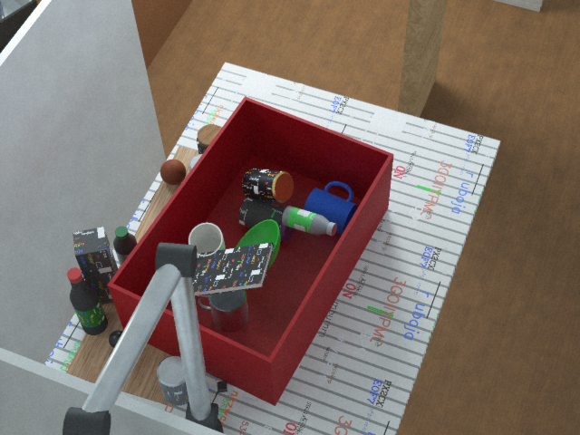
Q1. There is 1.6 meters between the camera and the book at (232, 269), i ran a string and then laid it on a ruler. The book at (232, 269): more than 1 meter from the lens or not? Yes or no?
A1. Yes.

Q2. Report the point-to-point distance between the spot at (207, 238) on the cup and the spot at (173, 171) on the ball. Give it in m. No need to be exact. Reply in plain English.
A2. I get 0.2 meters.

